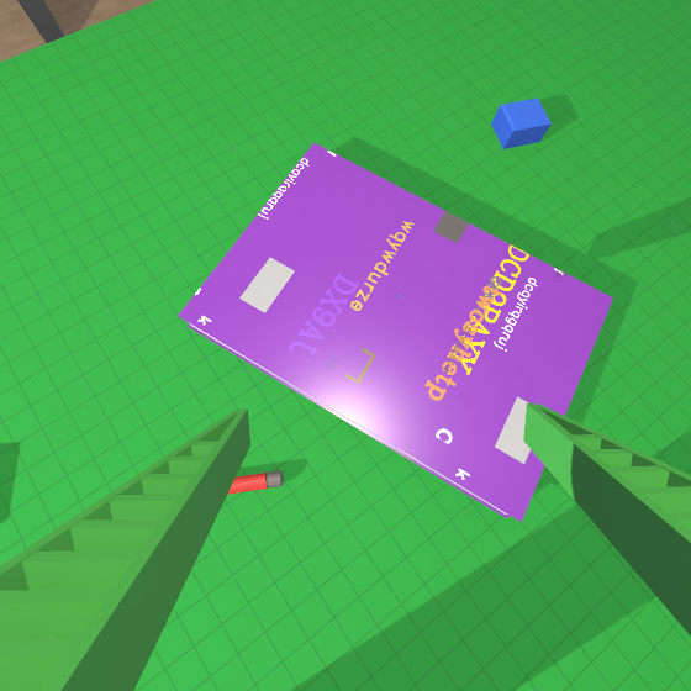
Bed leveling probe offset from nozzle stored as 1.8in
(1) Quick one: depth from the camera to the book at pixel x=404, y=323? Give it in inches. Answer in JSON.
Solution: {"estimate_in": 9.3}
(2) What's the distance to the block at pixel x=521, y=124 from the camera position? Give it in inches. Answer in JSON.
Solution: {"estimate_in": 11.1}
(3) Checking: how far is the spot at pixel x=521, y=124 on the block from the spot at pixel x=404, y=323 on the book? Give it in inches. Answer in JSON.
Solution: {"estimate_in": 6.8}
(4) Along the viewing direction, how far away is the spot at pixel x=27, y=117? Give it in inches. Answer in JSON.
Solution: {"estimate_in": 11.3}
